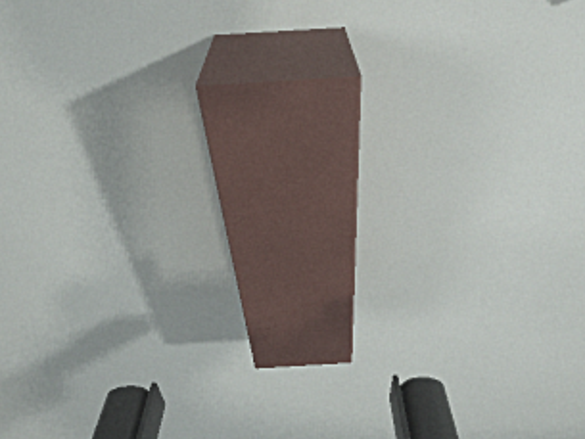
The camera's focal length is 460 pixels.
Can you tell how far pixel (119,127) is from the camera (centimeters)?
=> 16.6 centimetres.
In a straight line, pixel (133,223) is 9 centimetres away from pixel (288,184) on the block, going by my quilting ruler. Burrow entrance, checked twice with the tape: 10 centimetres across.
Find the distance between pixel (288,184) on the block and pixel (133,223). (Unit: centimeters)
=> 9 centimetres.
